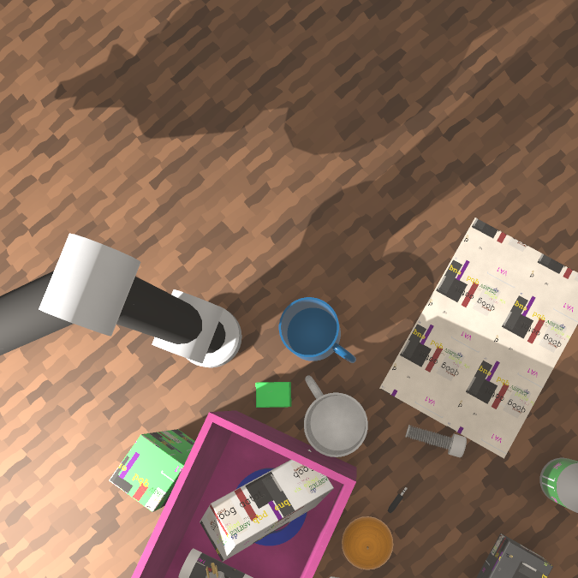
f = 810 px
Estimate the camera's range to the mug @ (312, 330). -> Roughly 121.9 cm.
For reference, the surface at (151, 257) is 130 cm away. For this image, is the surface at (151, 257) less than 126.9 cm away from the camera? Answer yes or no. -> No.
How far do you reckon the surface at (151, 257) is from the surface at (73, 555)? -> It comes to 47.9 cm.
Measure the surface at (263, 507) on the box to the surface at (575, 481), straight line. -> It comes to 41.9 cm.
